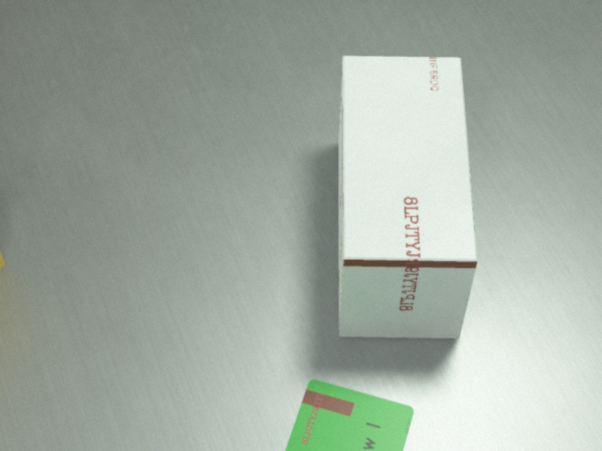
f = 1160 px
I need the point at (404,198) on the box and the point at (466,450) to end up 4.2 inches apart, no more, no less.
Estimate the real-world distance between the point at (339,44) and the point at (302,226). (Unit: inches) 5.4
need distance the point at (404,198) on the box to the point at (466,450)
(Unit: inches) 4.9
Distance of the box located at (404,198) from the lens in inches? 21.7
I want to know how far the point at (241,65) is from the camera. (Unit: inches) 27.5
